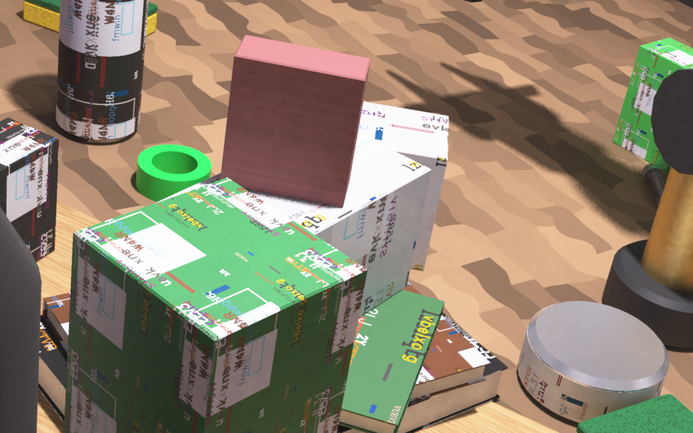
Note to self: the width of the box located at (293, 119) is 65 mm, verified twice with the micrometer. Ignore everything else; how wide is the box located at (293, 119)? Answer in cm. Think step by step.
Actual size ≈ 6.5 cm (as stated)
Answer: 6.5 cm
